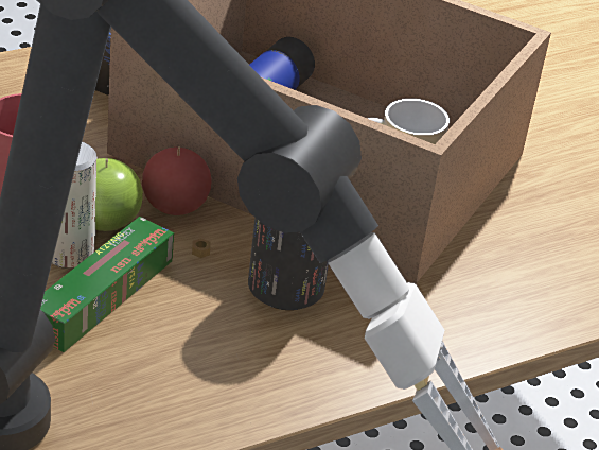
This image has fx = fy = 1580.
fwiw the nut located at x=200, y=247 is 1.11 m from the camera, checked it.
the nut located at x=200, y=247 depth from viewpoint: 1.11 m
